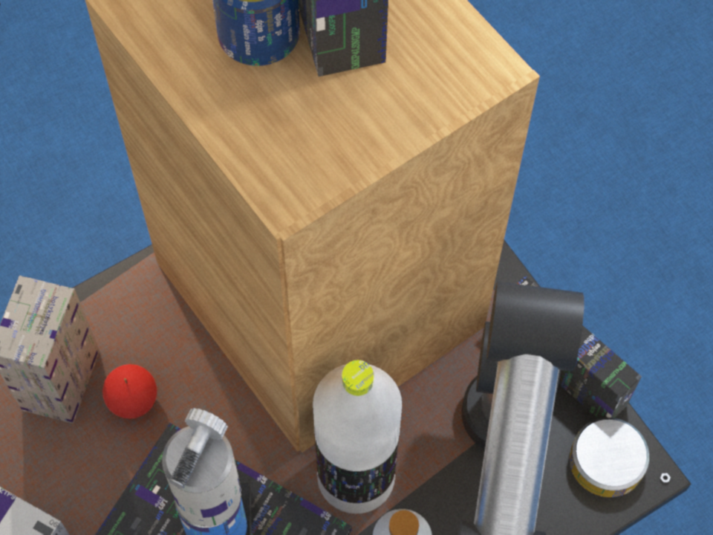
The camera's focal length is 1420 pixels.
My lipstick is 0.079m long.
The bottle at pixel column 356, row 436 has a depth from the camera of 1.4m.
